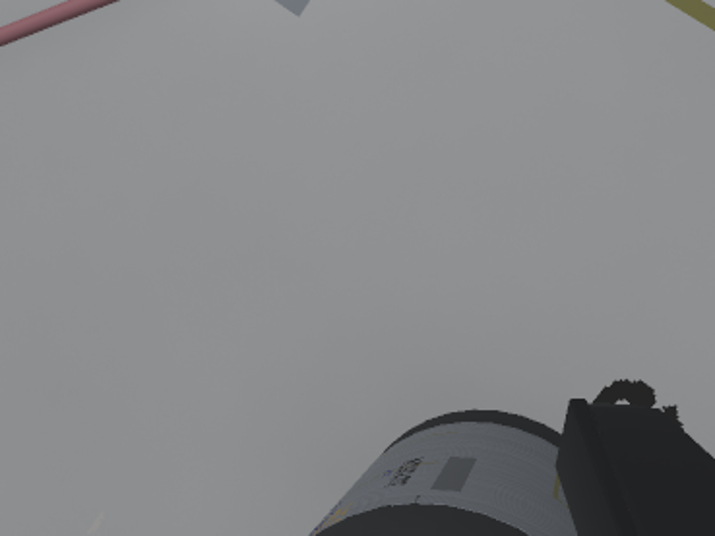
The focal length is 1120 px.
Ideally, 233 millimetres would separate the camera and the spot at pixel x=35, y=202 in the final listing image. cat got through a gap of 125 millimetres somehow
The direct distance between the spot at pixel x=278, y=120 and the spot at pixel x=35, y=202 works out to 65 millimetres.
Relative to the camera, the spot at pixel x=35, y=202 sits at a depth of 267 millimetres.
